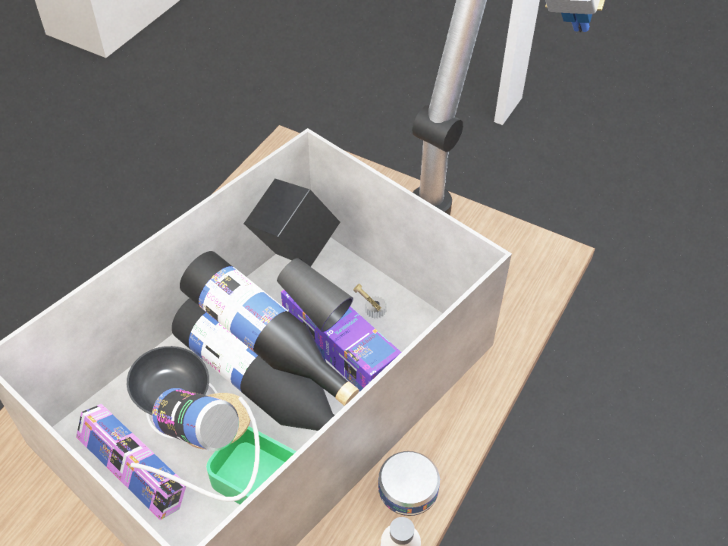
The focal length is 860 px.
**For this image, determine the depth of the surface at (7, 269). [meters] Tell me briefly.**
2.419 m, roughly.

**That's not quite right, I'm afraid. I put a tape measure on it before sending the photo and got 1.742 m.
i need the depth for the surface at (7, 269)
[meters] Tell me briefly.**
Depth: 1.742 m.

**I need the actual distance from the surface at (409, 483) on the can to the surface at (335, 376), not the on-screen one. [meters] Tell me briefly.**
I get 0.128 m.

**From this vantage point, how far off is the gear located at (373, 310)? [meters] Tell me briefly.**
That's 1.003 m.

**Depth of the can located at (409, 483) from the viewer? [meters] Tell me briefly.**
Depth: 0.85 m.

